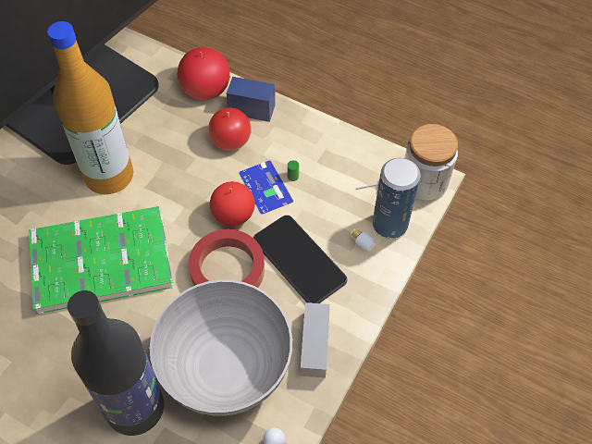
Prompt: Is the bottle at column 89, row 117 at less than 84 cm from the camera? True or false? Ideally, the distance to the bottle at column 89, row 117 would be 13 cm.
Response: False.

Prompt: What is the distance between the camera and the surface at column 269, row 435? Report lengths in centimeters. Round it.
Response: Roughly 98 cm.

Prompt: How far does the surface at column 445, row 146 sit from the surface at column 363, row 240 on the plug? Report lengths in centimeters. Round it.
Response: Roughly 18 cm.

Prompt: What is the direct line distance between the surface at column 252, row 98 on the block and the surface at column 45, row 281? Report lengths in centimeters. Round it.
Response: Roughly 41 cm.

